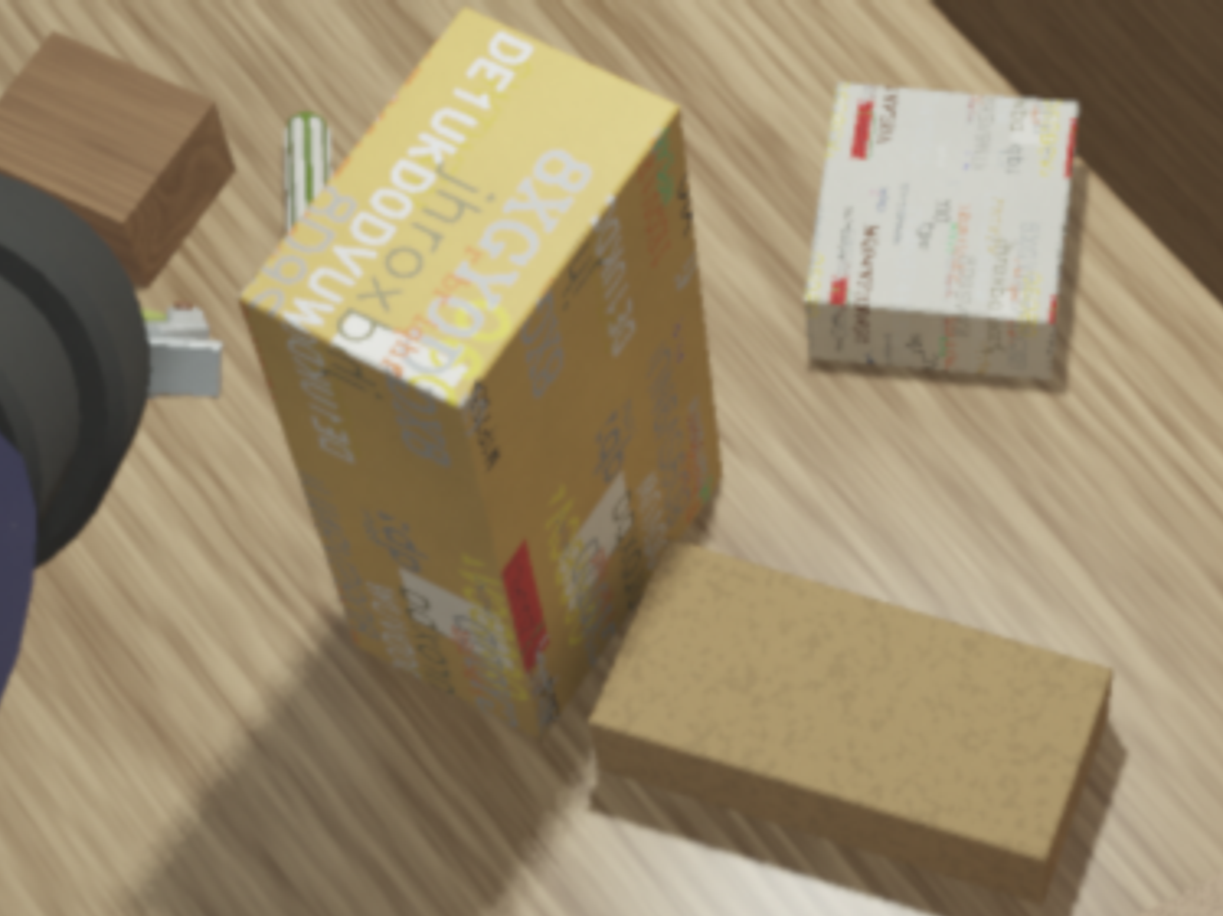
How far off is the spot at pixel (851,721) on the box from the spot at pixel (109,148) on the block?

About 11.3 in, straight-line.

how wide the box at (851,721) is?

I'd estimate 2.6 in.

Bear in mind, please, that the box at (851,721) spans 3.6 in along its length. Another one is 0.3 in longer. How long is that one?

That would be 3.9 in.

